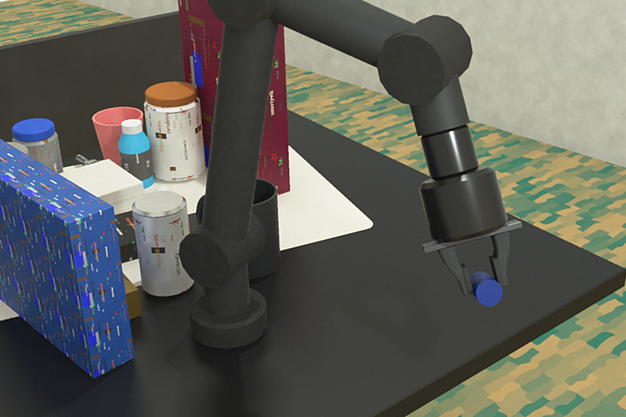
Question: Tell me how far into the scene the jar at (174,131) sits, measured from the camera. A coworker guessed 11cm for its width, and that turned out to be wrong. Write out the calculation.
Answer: Actual size ≈ 8.5 cm
Opposite edges: (147, 135), (202, 129)
Size in the image = √((202 - 147)² + (135 - 129)²) = 55 px
Focal length ≈ 890 px
Depth = focal length · actual size / size in the image = 890 · 8.5 / 55 = 137.5 cm
